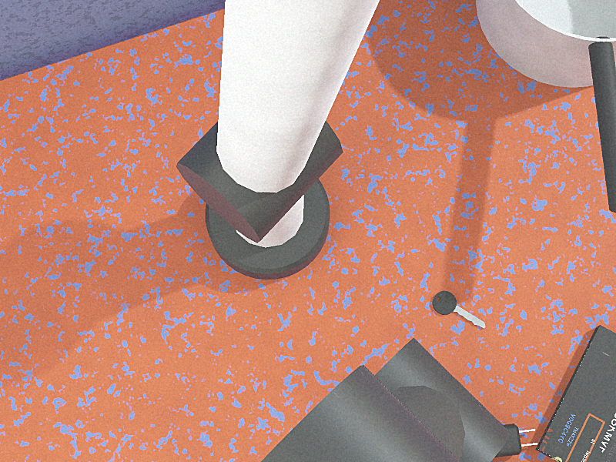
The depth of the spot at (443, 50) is 1.041 meters.
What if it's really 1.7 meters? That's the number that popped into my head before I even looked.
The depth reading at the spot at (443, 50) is 1.041 meters.
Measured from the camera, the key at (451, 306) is 0.969 meters away.
